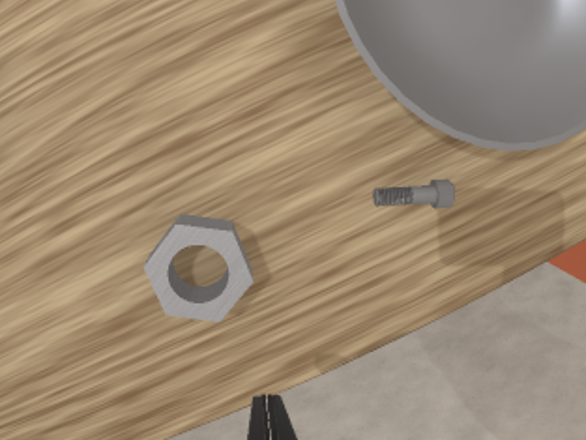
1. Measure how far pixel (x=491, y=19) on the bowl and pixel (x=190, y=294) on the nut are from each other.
179 millimeters
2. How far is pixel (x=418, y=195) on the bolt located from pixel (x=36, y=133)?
It's about 165 millimeters.
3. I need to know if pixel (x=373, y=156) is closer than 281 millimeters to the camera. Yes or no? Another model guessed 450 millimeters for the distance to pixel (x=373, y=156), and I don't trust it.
yes
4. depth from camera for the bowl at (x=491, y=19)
Roughly 214 millimeters.
